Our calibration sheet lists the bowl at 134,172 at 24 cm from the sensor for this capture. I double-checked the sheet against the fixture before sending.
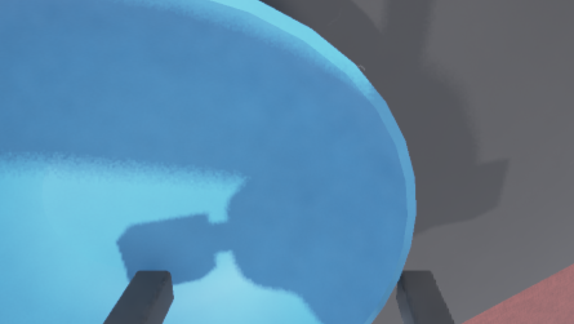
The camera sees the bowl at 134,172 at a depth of 24 cm.
